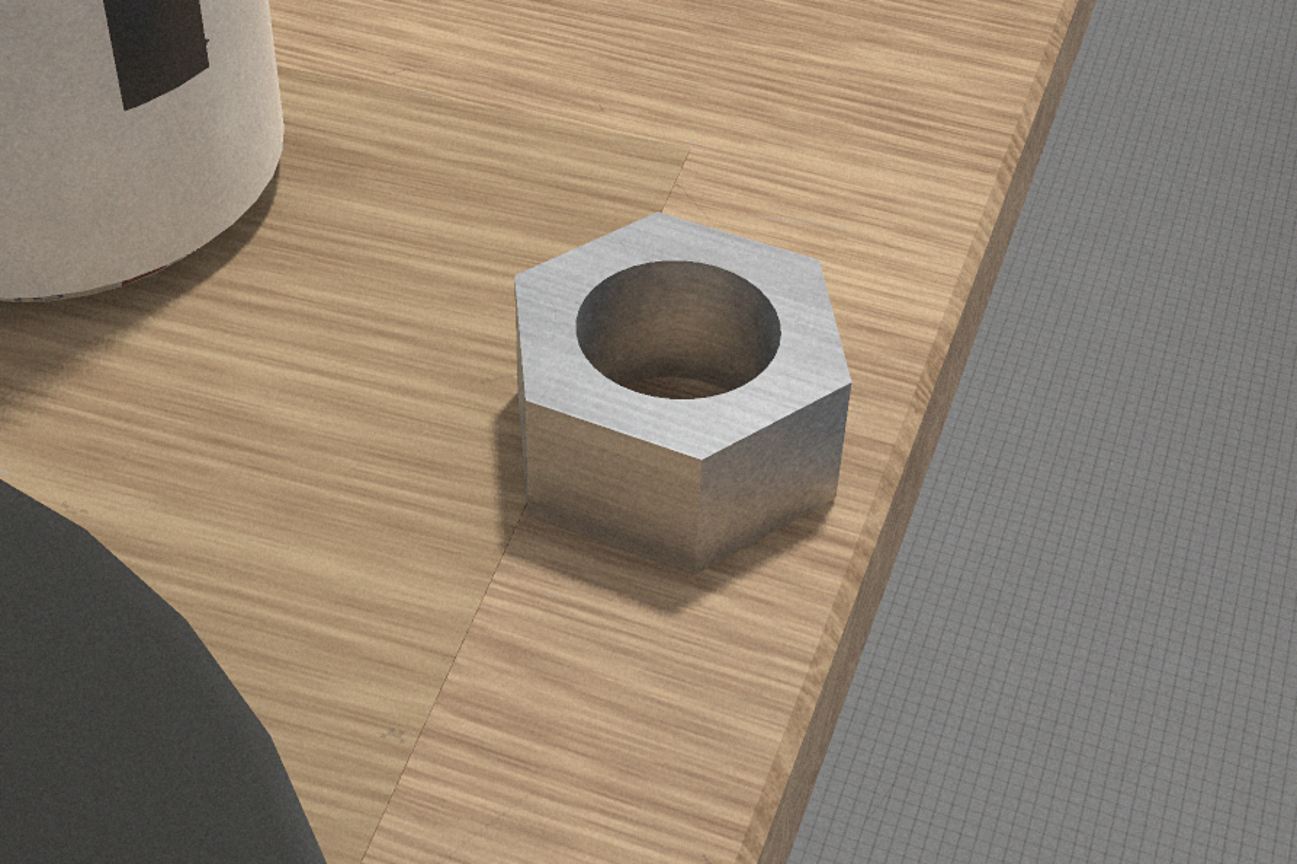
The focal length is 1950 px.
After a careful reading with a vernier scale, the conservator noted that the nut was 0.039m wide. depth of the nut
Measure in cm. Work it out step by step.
Actual size = 3.9 cm (as stated)
Endpoints: (519, 397), (850, 388)
Apparent size = sqrt((850 - 519)^2 + (397 - 388)^2) = 331 px
Depth = focal length * actual size / apparent size = 1950 * 3.9 / 331 = 23.0 cm
